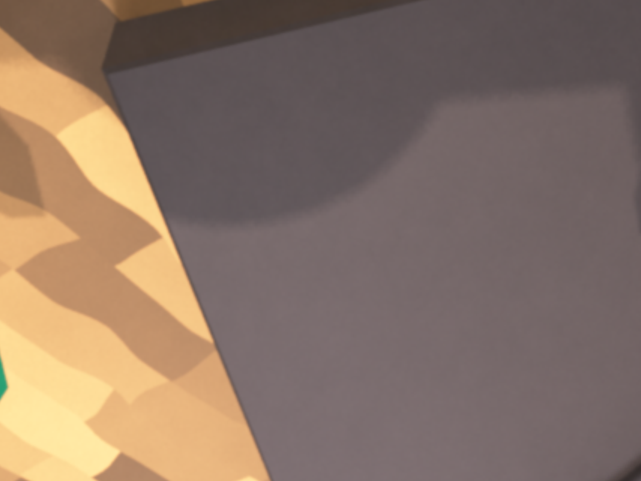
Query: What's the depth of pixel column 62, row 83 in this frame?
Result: Roughly 141 millimeters
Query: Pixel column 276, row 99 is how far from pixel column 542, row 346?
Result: Roughly 76 millimeters
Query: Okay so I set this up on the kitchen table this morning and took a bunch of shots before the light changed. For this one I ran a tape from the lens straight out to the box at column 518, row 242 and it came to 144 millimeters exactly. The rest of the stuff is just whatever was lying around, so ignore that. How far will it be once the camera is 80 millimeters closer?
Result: 64 millimeters
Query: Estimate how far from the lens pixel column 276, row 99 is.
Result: Roughly 124 millimeters
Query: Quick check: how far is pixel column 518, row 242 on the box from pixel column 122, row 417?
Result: Roughly 101 millimeters
